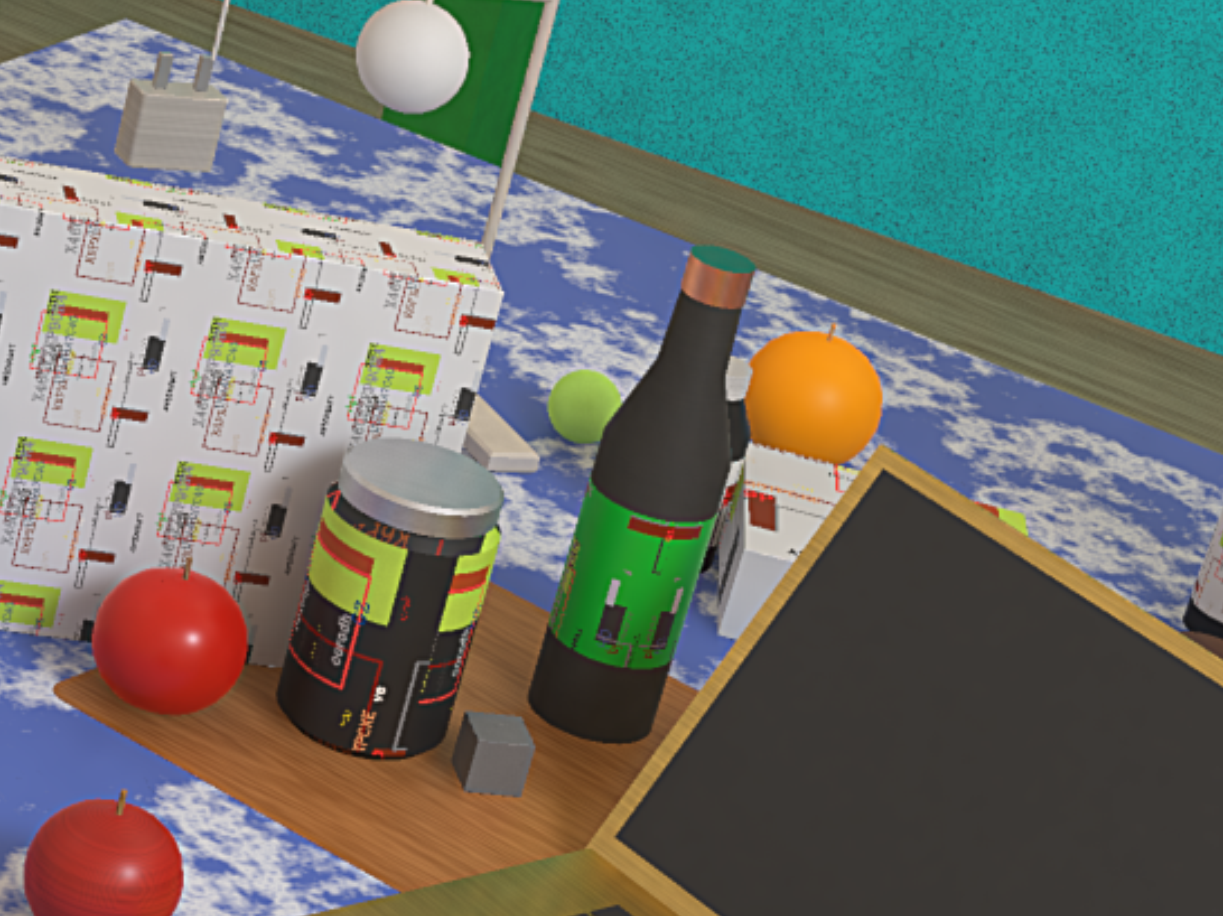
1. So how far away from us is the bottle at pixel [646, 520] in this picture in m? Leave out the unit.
1.72
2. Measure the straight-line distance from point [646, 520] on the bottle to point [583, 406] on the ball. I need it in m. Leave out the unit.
0.34
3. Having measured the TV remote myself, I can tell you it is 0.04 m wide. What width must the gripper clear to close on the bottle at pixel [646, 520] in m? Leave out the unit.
0.06
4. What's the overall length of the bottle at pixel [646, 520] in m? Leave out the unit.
0.24
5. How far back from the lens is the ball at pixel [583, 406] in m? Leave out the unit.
2.05
